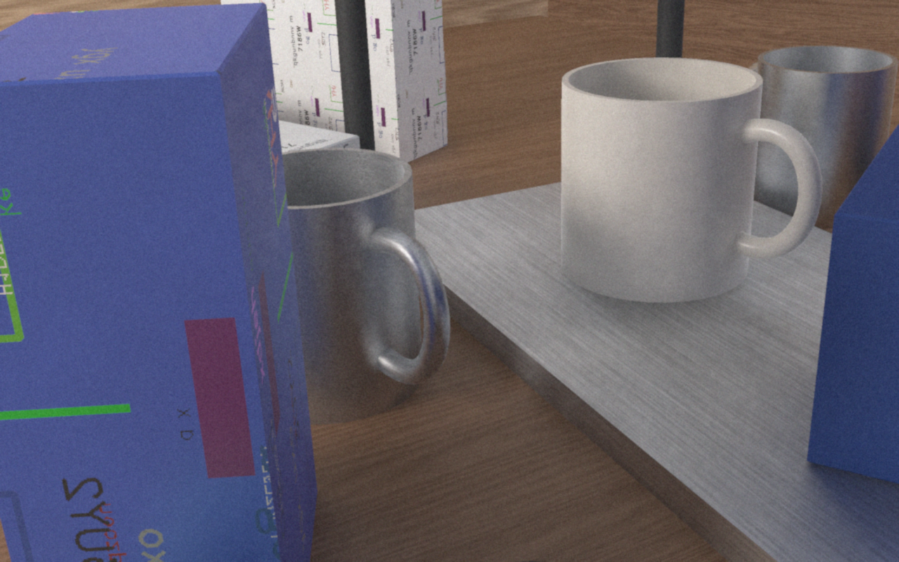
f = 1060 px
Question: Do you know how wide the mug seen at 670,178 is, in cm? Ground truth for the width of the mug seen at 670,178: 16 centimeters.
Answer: 16 centimeters

